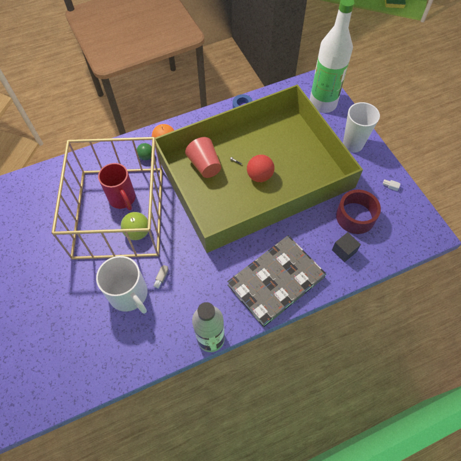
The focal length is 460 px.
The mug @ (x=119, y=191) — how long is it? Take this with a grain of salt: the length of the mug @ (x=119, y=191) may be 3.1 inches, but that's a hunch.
Roughly 4.2 inches.
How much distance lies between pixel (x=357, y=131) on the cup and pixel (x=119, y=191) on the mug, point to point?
Around 22.6 inches.
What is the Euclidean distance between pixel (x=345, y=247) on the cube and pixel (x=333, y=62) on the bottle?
I get 17.4 inches.
